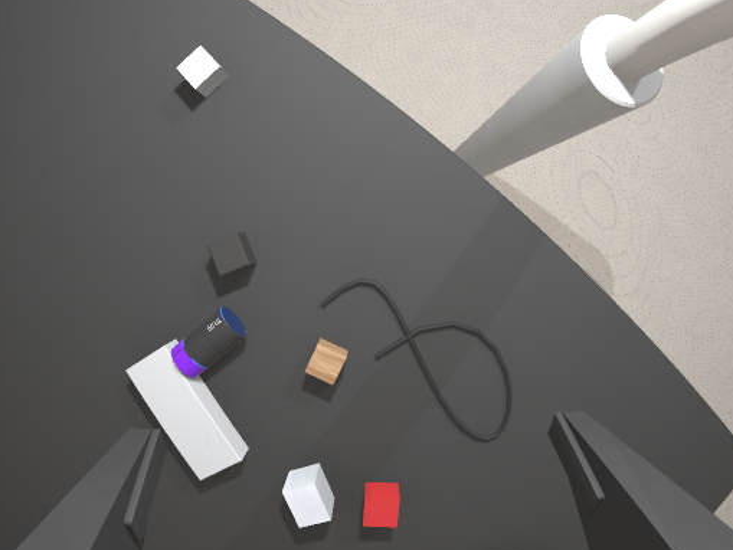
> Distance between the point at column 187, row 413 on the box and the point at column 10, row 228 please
0.272m
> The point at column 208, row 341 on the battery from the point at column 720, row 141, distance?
1.587m
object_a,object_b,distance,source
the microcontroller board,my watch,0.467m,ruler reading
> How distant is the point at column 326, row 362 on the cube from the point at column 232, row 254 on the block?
0.115m
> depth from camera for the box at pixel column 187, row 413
0.392m
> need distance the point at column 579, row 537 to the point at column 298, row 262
0.407m
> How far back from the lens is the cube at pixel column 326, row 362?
0.387m
